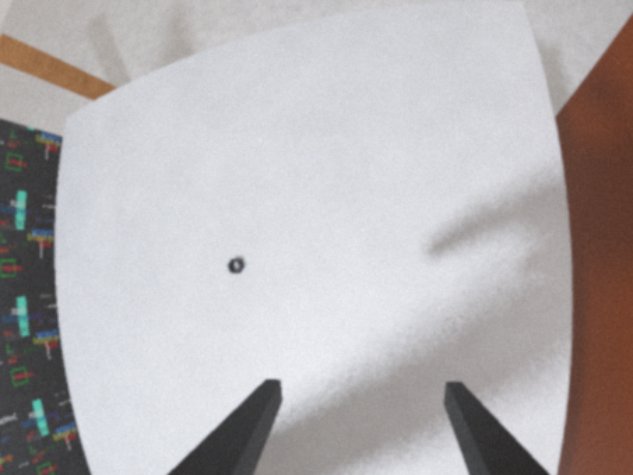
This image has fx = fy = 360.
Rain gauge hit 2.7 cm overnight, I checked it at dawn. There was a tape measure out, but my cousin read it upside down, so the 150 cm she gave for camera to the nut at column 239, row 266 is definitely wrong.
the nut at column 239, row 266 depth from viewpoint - 38 cm
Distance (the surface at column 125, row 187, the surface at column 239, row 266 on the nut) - 23.2 cm
